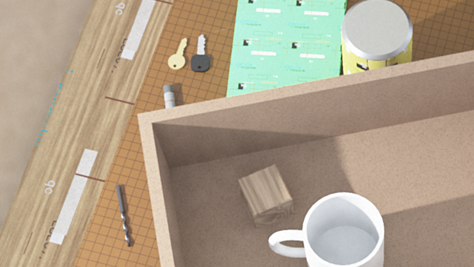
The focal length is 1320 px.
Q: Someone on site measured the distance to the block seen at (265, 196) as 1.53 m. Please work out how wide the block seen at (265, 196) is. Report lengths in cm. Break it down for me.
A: Distance: about 153.0 cm (your figure)
Edge pixels: (245, 205), (286, 187)
Size in pixels = sqrt((286 - 245)^2 + (205 - 187)^2) = 45 px
Real size = distance * size in pixels / focal length = 153.0 * 45 / 1320 = 5.2 cm
